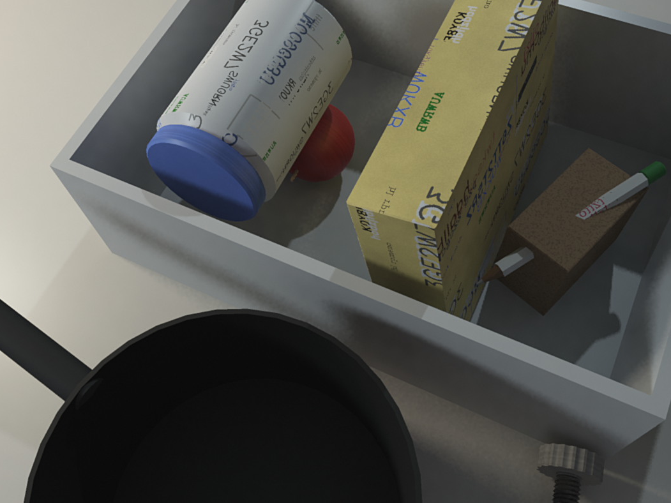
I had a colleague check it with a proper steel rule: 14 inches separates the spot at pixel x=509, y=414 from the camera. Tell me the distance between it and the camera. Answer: The range from the camera to the spot at pixel x=509, y=414 is 14 inches.
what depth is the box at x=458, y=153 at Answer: In camera coordinates, the box at x=458, y=153 has a depth of 11 inches.
